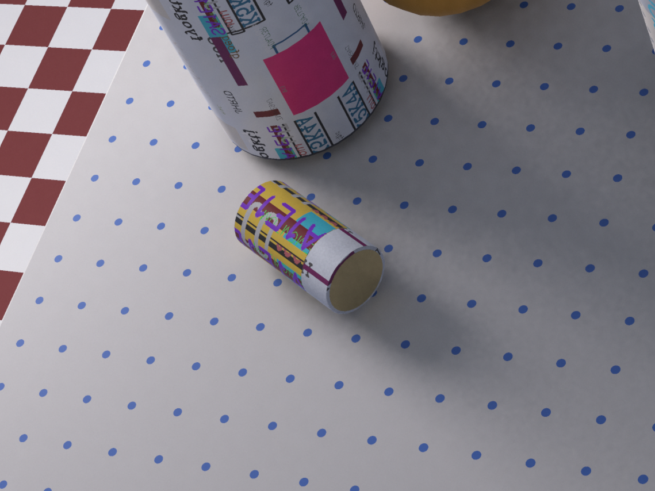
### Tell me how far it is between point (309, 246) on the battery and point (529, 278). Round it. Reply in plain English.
Measured point to point, point (309, 246) on the battery and point (529, 278) are 7 cm apart.

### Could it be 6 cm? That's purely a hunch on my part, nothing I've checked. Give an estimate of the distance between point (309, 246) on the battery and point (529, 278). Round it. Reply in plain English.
The direct distance between point (309, 246) on the battery and point (529, 278) works out to 7 cm.

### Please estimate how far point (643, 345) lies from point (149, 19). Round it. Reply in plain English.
A string stretched from point (643, 345) to point (149, 19) would measure 26 cm.

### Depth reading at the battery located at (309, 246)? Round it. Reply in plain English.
Along the camera's viewing axis, the battery located at (309, 246) is 69 cm out.

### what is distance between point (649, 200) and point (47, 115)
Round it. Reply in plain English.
Between point (649, 200) and point (47, 115), the distance is 116 cm.

